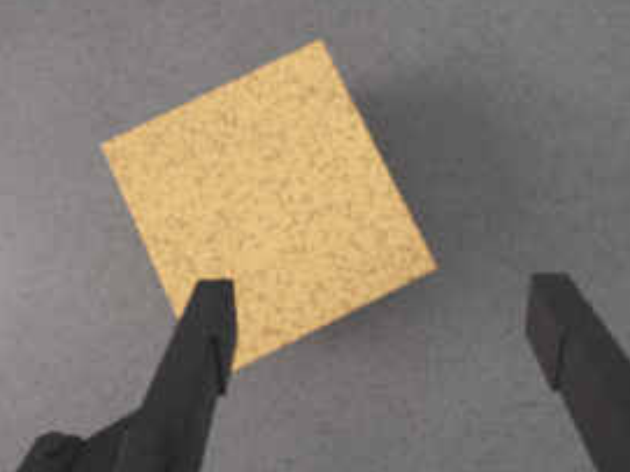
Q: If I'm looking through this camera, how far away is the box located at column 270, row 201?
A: Maybe 0.204 m.
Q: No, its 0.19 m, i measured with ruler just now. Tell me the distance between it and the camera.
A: 0.19 m, as you mentioned.
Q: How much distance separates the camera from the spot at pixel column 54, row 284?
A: It's 0.269 m away.
